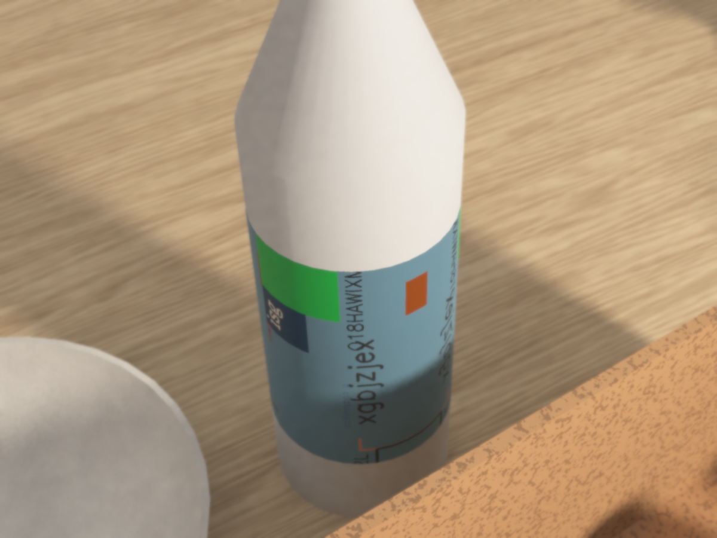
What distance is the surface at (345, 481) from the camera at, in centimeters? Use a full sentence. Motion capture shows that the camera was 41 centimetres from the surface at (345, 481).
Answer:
The depth at the surface at (345, 481) is 41 centimetres.
